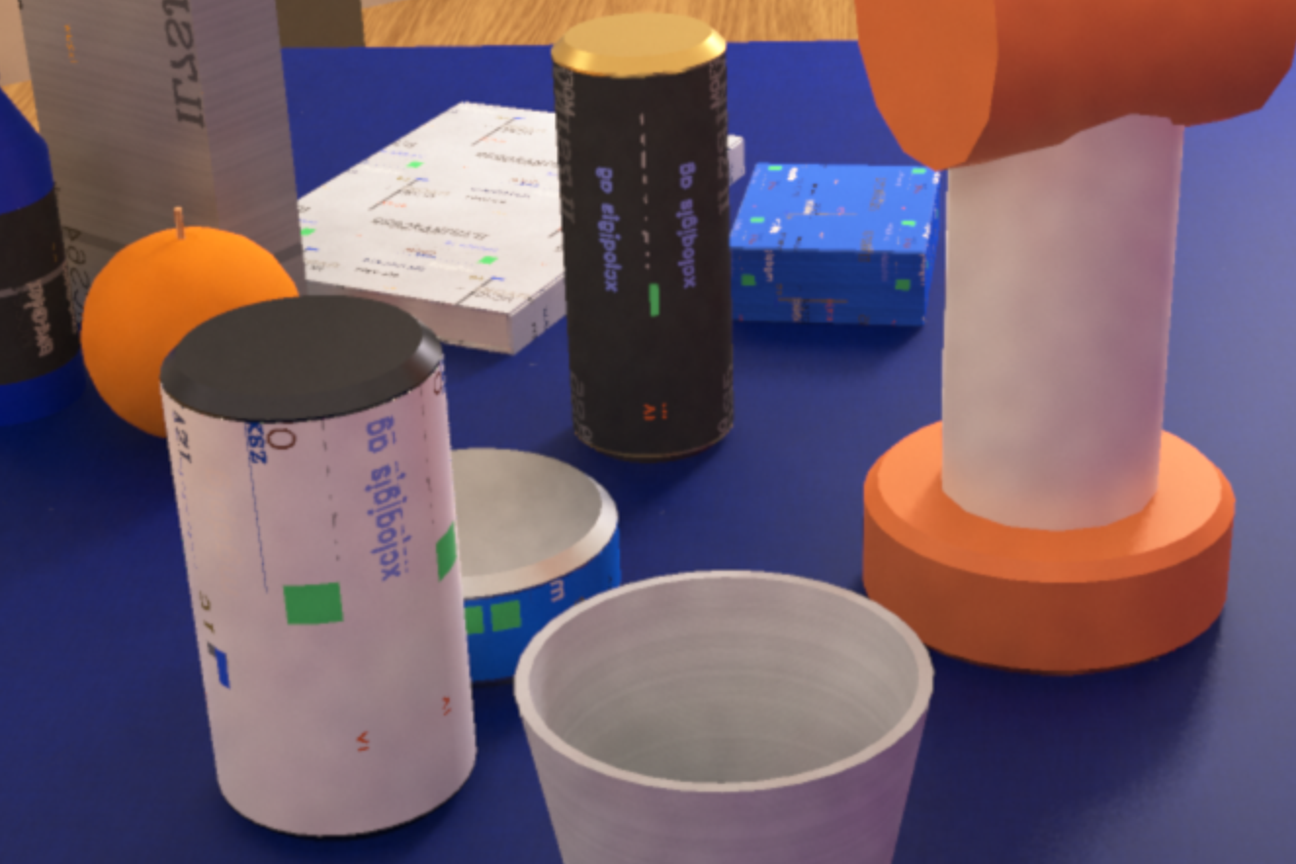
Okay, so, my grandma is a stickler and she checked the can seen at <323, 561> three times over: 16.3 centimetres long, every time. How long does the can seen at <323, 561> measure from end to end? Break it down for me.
True size ≈ 16.3 cm, as given
Answer: 16.3 cm
